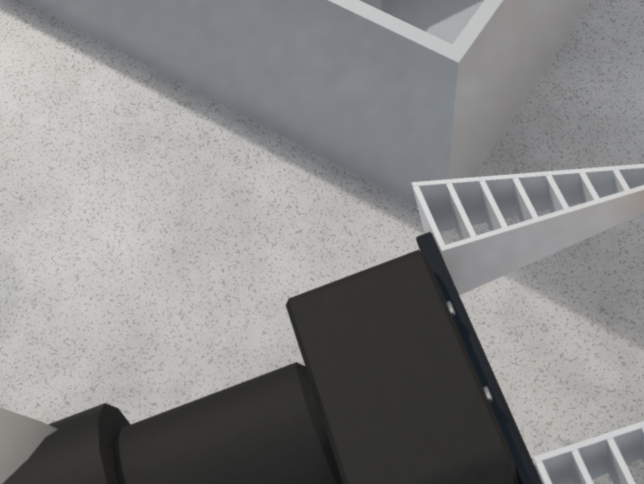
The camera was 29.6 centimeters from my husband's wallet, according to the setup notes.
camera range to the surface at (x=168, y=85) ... 56.8 centimeters
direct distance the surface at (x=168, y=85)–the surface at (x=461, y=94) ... 18.4 centimeters
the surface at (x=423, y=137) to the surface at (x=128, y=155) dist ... 15.6 centimeters
